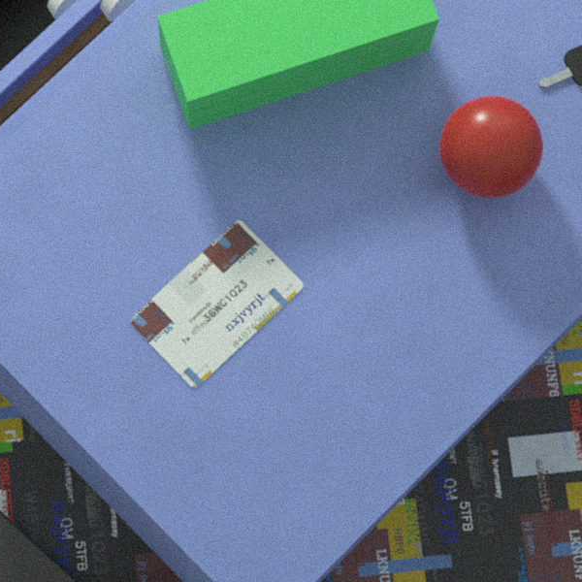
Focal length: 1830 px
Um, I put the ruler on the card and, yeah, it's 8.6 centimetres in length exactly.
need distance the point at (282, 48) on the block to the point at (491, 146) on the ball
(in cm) 12.7
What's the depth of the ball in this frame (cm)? 98.9
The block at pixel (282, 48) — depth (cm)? 100.7
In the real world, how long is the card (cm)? 8.6
